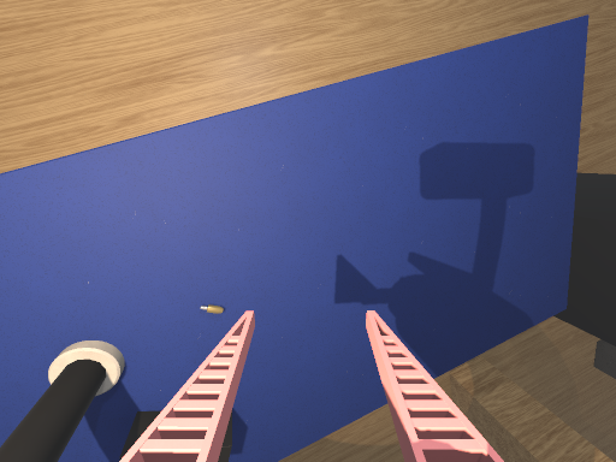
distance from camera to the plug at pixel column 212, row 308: 418 mm
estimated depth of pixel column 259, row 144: 383 mm
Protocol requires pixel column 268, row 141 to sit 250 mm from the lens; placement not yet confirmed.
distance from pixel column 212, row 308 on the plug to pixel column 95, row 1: 961 mm
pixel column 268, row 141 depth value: 385 mm
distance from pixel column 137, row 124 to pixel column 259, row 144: 698 mm
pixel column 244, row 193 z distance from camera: 395 mm
